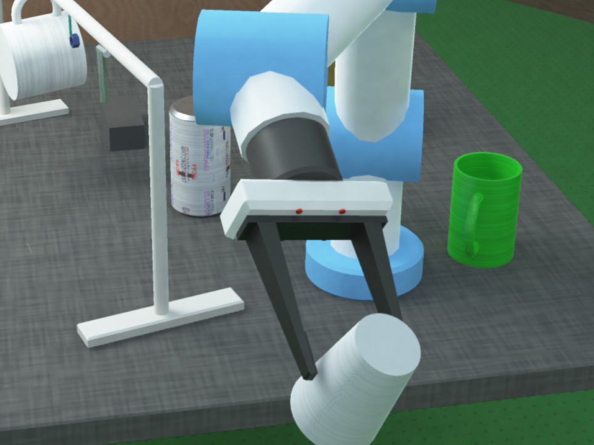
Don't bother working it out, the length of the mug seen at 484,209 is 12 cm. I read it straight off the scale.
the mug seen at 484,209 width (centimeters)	6.6
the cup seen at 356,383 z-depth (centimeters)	86.1
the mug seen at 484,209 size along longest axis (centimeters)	12
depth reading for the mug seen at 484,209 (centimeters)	135.9
